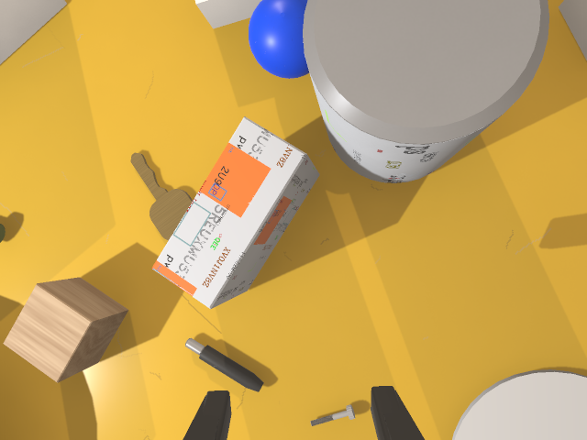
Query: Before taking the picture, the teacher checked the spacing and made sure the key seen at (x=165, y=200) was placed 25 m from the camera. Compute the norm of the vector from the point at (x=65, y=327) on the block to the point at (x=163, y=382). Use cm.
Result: 6 cm
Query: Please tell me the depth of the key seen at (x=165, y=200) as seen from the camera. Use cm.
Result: Roughly 25 cm. The 25 m figure must have the wrong number or unit.
